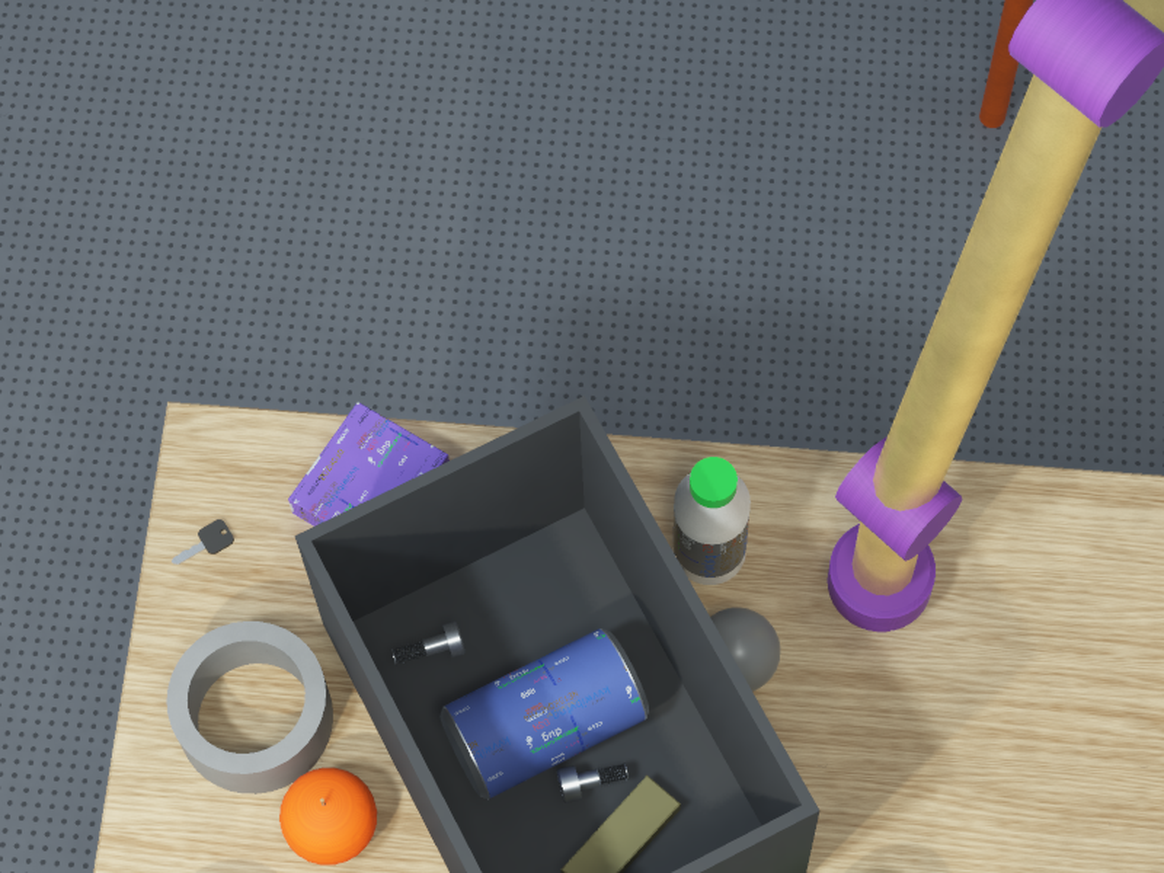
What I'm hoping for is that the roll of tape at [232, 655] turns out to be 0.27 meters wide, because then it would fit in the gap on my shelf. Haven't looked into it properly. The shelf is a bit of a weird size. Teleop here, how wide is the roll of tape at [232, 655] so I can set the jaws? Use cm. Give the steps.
Distance ≈ 182.4 cm
Edge pixels: (179, 743), (321, 672)
Apparent span = √((321 - 179)² + (743 - 672)²) = 159 px
Focal length ≈ 2840 px
Actual span = distance × apparent span / focal length = 182.4 × 159 / 2840 = 10.2 cm
